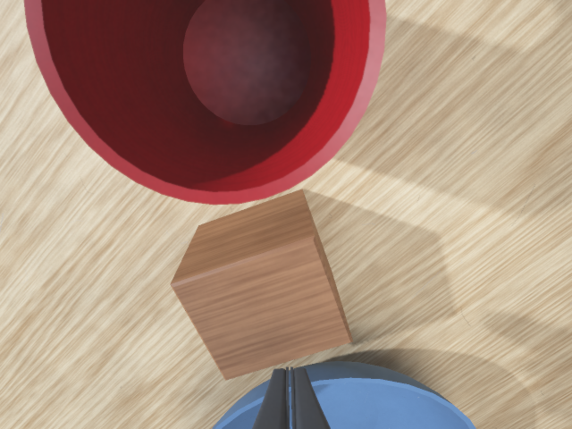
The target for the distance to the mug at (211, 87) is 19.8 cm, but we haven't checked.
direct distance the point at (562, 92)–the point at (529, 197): 5.7 cm.
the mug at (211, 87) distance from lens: 16.7 cm.
